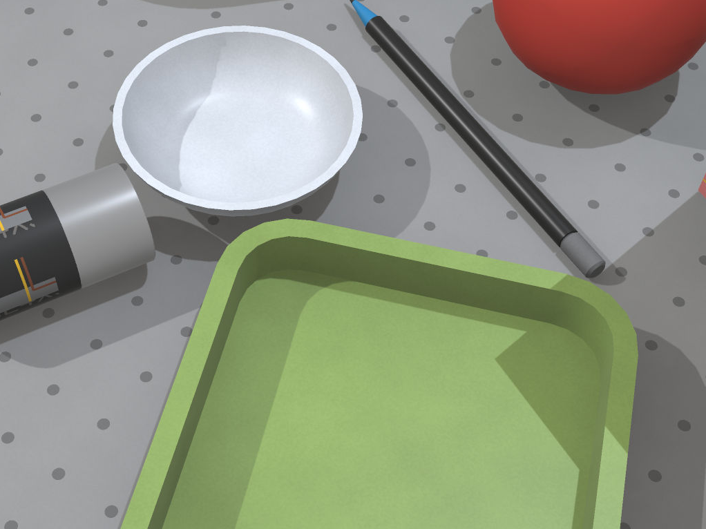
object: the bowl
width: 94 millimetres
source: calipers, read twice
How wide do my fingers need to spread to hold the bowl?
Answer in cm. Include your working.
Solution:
Actual size ≈ 9.4 cm (given)
No estimate is needed, so the answer is 9.4 cm.
